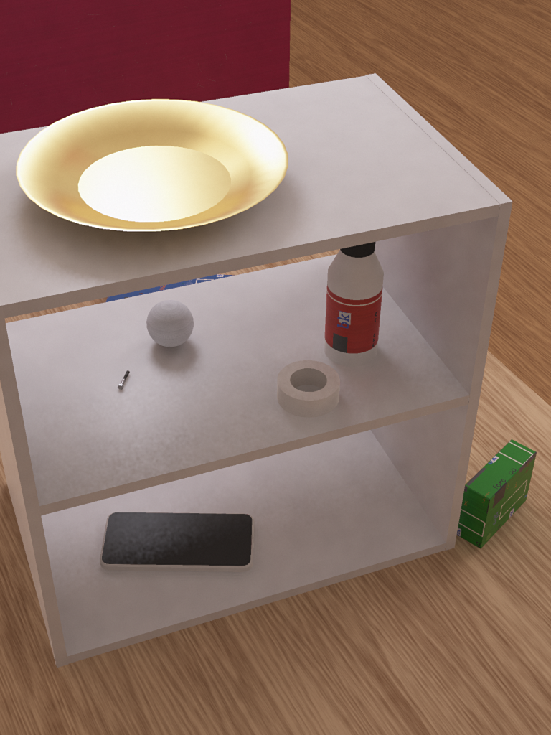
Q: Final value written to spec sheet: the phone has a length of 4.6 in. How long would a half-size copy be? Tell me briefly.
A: That comes to 2.3 in.
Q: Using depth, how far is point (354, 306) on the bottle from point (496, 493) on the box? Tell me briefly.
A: I get 7.8 in.
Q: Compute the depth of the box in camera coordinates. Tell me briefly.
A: That's 32.8 in.
